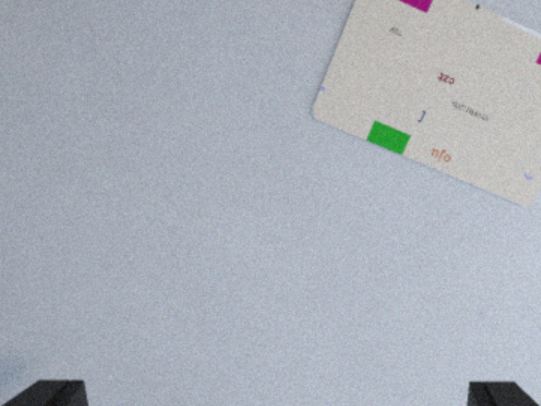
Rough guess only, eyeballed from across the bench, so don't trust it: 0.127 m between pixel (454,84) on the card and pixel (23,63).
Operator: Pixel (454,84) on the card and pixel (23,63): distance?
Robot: About 0.146 m
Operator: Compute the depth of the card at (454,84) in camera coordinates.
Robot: About 0.204 m
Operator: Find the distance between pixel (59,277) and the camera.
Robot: About 0.242 m
